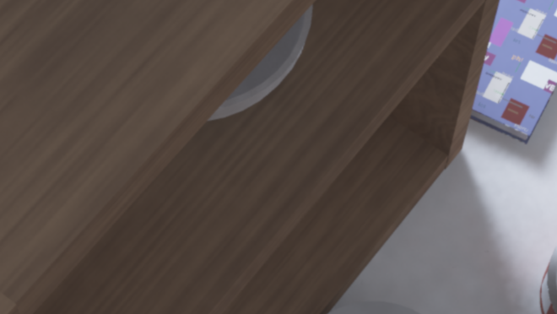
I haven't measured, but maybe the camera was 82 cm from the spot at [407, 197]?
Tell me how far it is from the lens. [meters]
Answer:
0.895
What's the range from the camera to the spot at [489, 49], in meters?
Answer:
0.948
